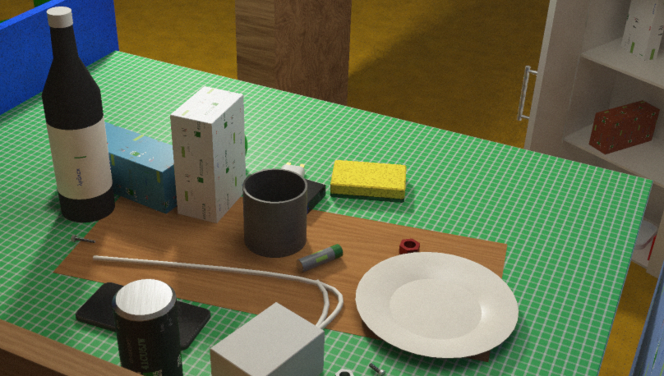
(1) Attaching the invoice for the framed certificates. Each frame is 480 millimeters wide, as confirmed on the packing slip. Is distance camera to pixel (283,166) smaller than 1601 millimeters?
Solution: yes
